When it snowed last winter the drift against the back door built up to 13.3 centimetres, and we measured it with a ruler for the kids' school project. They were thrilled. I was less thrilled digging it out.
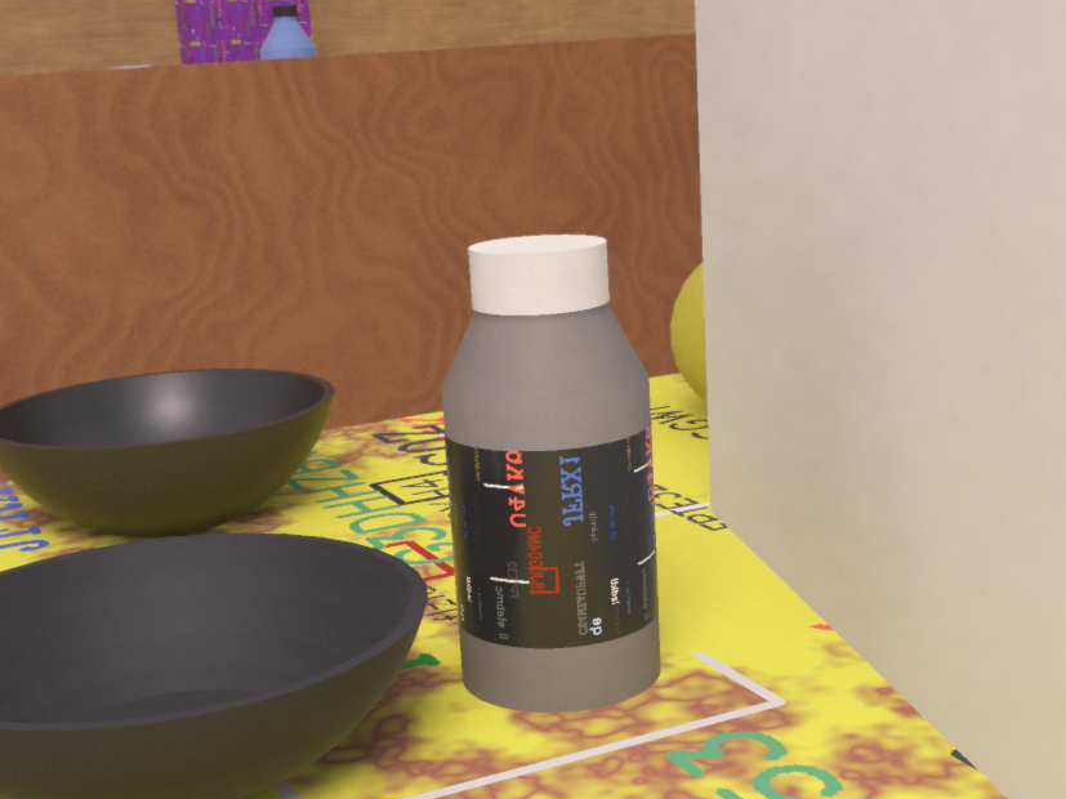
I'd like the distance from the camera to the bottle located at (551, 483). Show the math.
Actual span ≈ 10.3 cm
Edges: (536, 235), (564, 711)
Span in the image = √((564 − 536)² + (711 − 235)²) = 477 px
Focal length ≈ 1610 px
Distance = focal length × actual span / span in the image = 1610 × 10.3 / 477 = 34.8 cm
